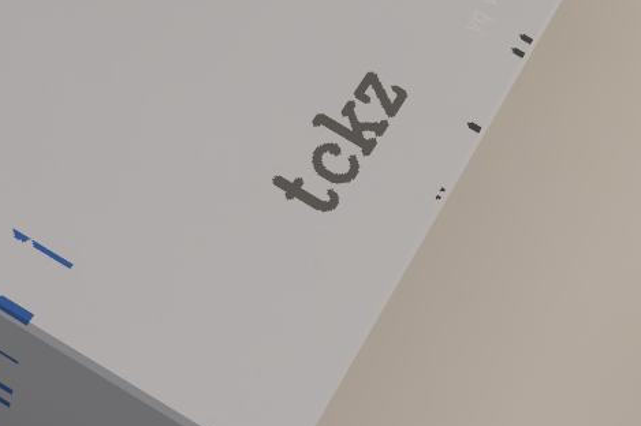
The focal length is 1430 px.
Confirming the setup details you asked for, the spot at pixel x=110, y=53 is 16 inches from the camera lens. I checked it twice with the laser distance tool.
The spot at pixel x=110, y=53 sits 16 inches from the camera.
